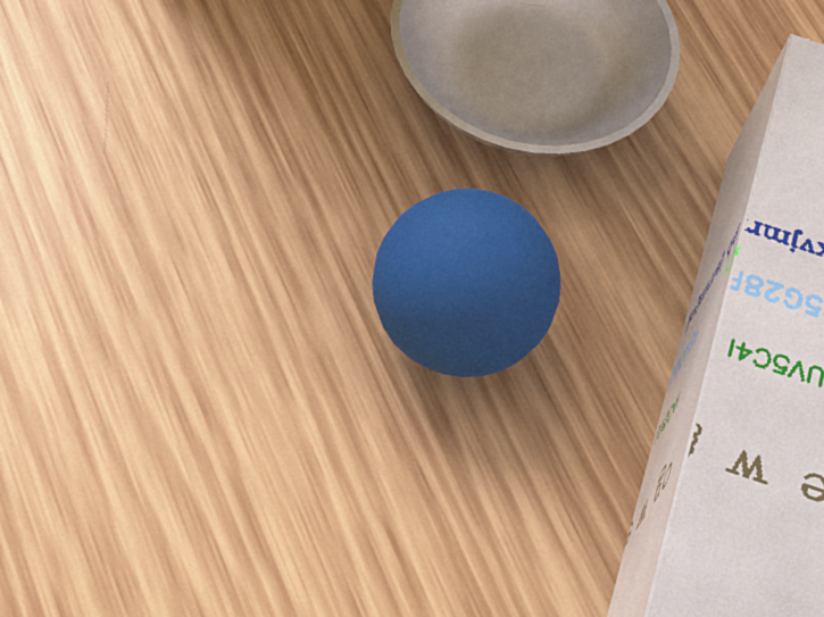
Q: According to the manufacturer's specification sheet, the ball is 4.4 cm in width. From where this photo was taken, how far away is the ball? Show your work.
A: Real size ~ 4.4 cm (from the question)
Endpoints: (372, 282), (560, 282)
Size in the image = 560 - 372 = 188 px
Focal length ~ 1500 px
Depth = focal length * real size / size in the image = 1500 * 4.4 / 188 = 35.1 cm
